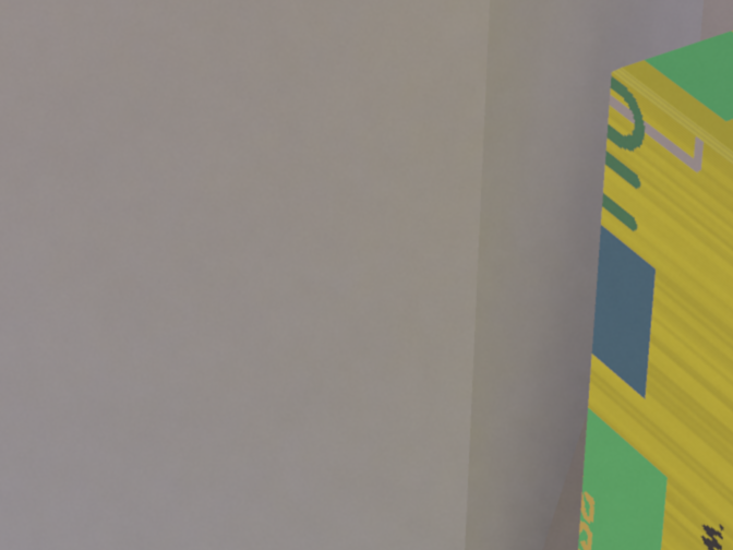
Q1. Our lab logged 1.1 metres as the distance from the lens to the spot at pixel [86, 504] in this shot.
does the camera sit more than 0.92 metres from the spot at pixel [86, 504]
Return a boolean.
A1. true

